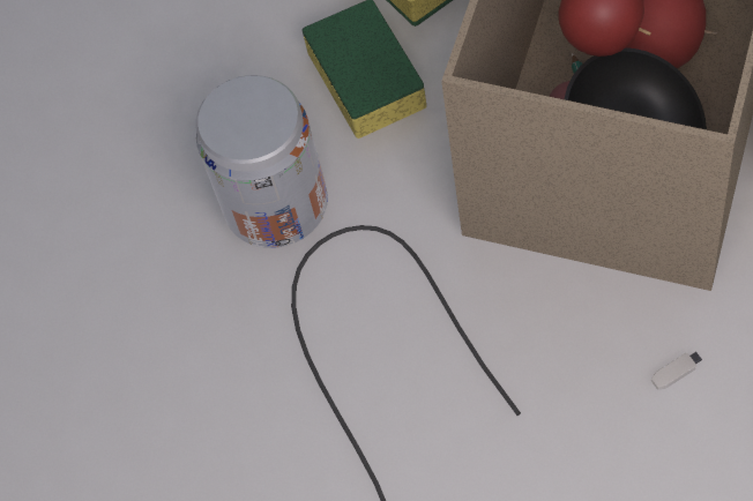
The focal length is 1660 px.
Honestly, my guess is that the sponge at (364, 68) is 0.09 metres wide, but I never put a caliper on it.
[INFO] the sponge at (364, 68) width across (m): 0.07
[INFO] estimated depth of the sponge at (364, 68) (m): 1.33
